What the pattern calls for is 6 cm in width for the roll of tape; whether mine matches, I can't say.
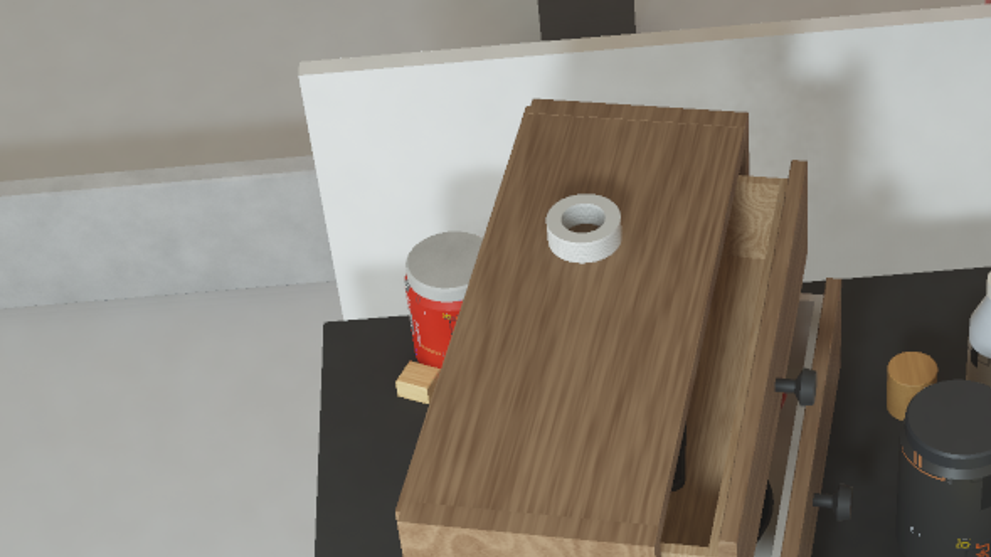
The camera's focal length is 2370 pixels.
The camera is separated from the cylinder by 187 cm.
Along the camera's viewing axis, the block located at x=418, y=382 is 194 cm out.
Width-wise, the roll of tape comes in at 5 cm.
